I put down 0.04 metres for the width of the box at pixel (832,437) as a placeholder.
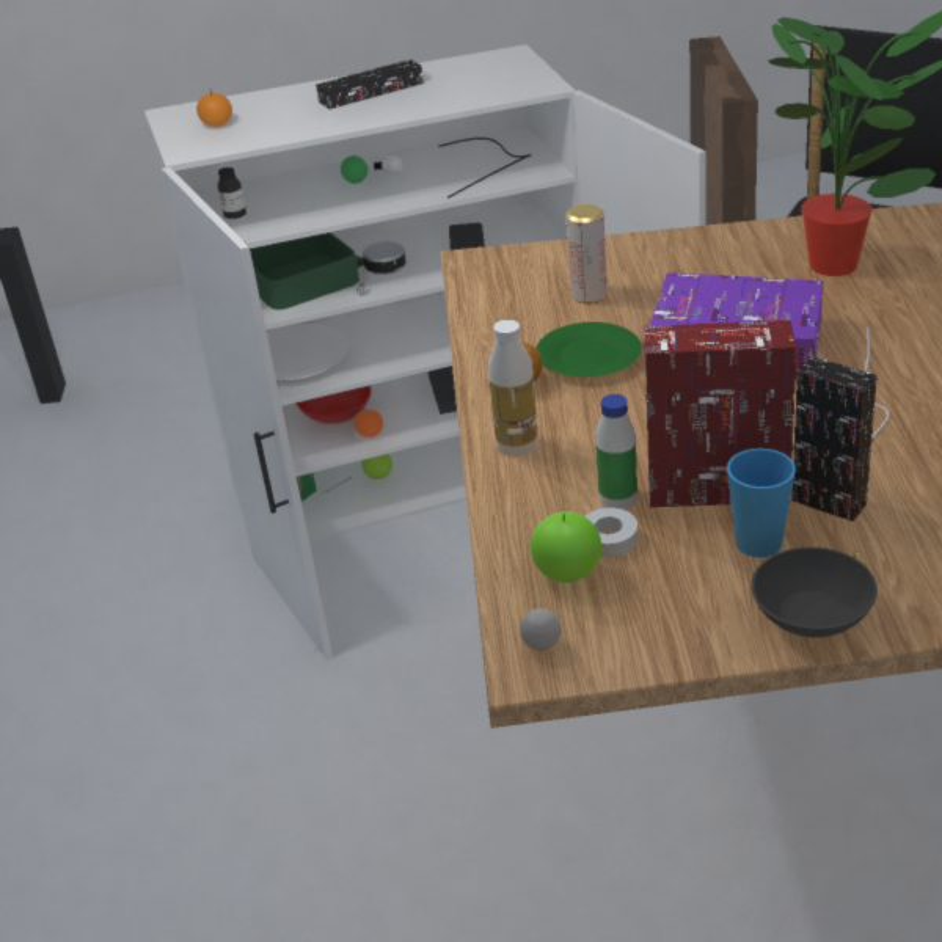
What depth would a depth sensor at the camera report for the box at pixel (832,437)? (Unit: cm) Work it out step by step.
Physical size ~ 8.5 cm
Edge pixels: (795, 435), (870, 441)
Size in pixels = sqrt((870 - 795)**2 + (441 - 435)**2) = 75 px
Focal length ~ 1460 px
Depth = focal length * physical size / size in pixels = 1460 * 8.5 / 75 = 165.5 cm
